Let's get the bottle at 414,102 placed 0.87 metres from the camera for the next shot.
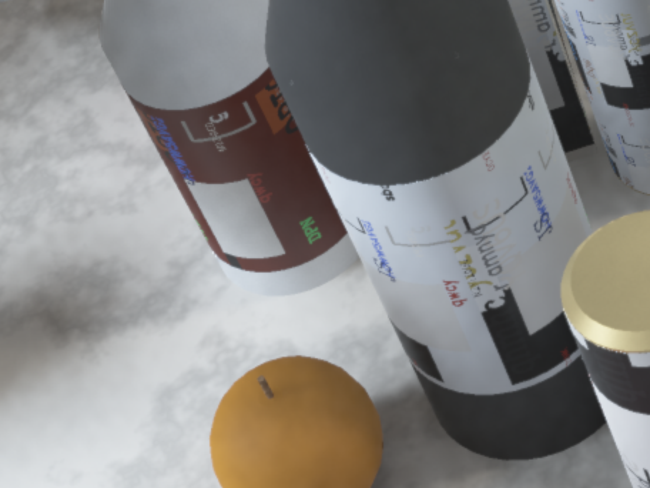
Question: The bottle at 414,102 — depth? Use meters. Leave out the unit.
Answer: 0.691

